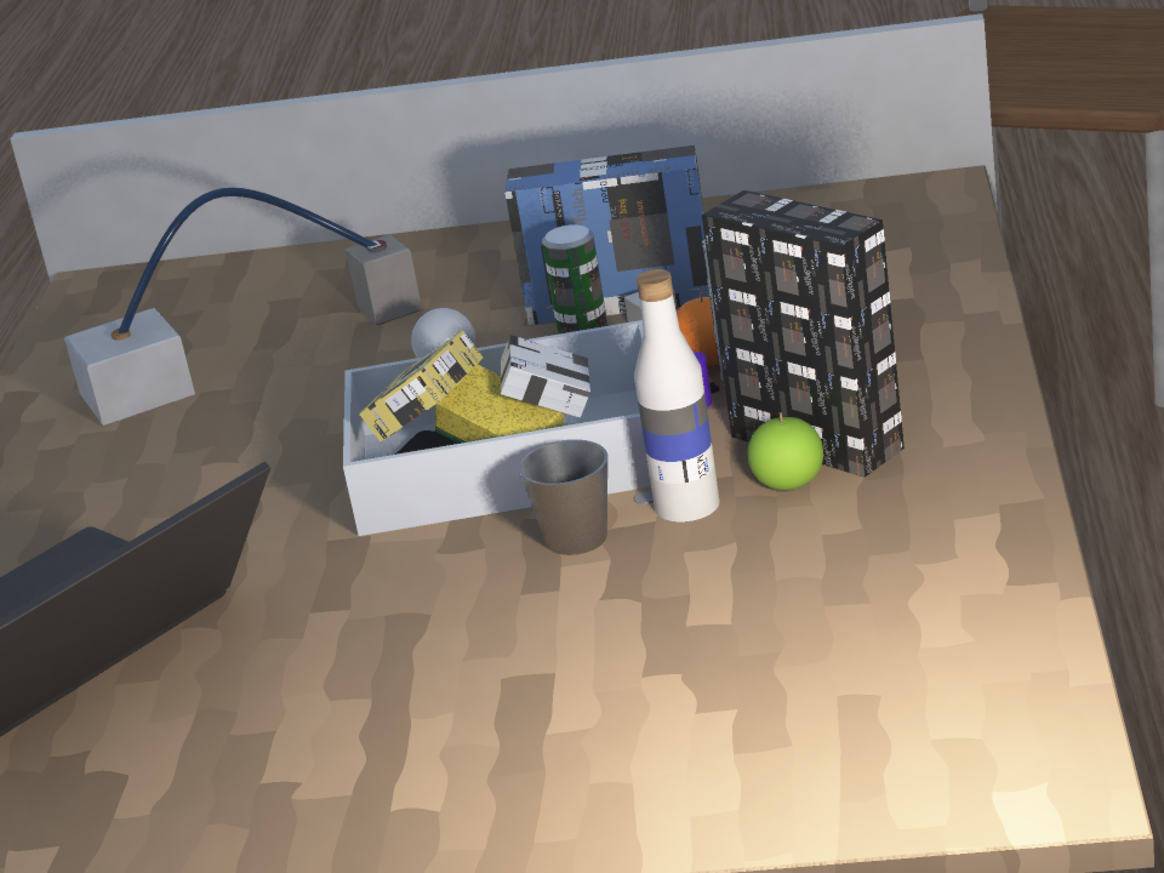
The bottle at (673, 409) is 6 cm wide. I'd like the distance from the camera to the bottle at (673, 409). about 216 cm
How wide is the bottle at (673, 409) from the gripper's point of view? 6 cm
